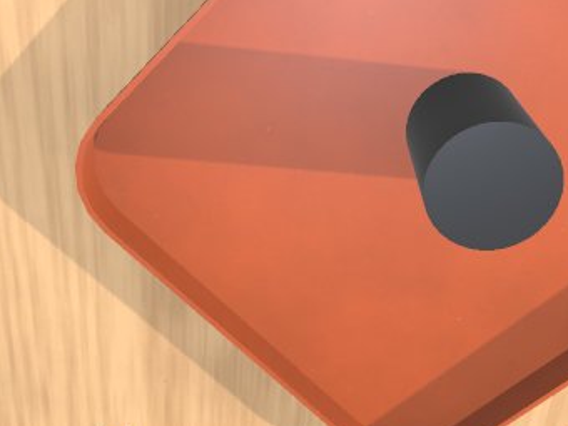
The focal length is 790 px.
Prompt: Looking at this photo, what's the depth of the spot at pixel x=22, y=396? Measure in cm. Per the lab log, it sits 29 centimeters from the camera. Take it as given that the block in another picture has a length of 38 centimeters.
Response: 29

